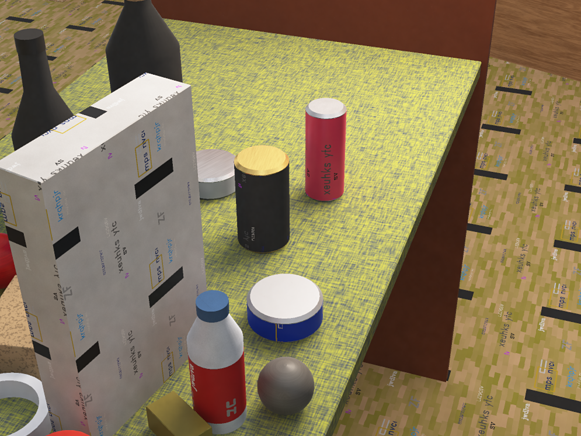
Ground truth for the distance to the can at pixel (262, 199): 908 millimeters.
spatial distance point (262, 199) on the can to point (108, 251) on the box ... 271 millimeters
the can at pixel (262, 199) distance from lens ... 908 millimeters
